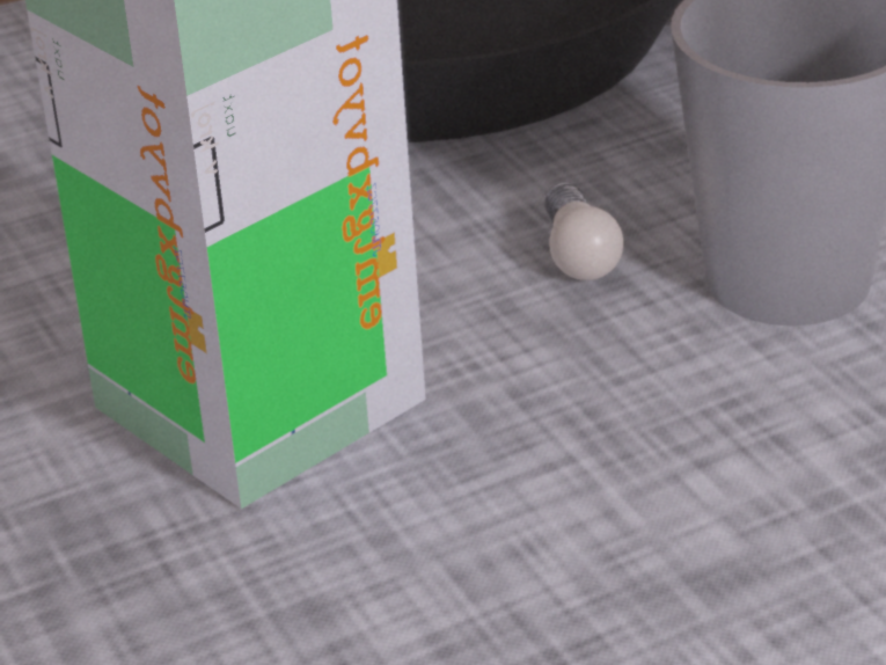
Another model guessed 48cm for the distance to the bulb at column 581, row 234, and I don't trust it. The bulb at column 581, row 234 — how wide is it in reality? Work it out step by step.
Distance ≈ 75.9 cm
Edges: (553, 260), (598, 208)
Span in the image = √((598 − 553)² + (260 − 208)²) = 69 px
Focal length ≈ 2310 px
Actual span = distance × span in the image ÷ focal length = 75.9 × 69 ÷ 2310 = 2.3 cm
